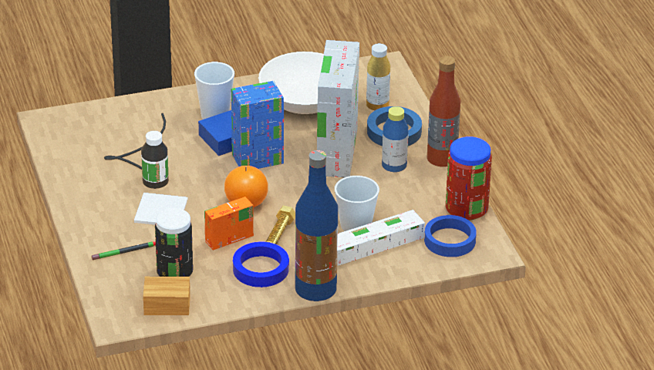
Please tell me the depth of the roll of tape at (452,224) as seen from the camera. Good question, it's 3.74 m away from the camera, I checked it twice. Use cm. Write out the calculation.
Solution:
Depth = 374.0 cm (from the question)
There's nothing to calculate: the depth is 374.0 cm.
